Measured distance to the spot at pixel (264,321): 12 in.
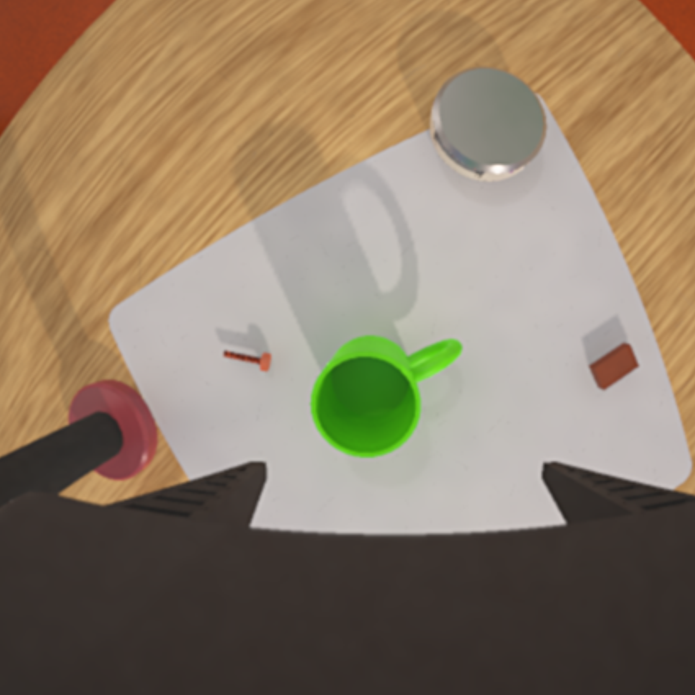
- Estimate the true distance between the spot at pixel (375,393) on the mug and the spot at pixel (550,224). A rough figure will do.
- 7 in
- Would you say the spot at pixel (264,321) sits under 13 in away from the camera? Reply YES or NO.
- YES
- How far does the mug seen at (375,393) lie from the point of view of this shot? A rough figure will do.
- 12 in
